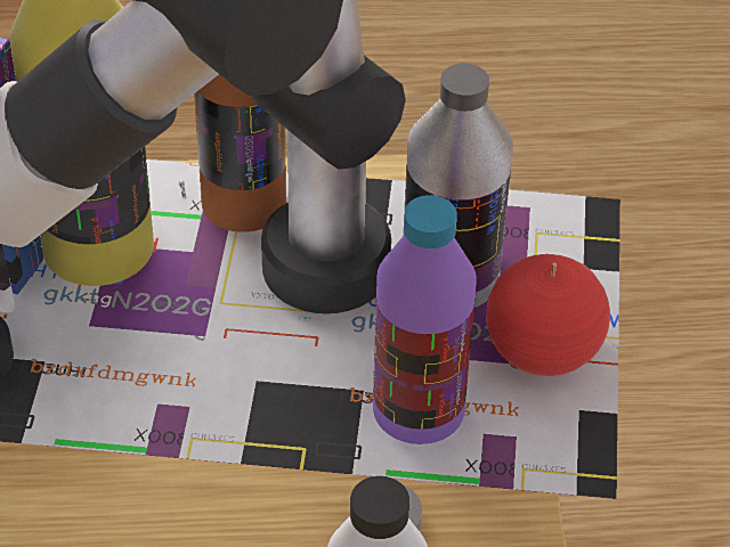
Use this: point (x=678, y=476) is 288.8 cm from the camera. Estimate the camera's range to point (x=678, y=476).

288.8 cm.

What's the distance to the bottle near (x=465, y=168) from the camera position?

149.5 cm.

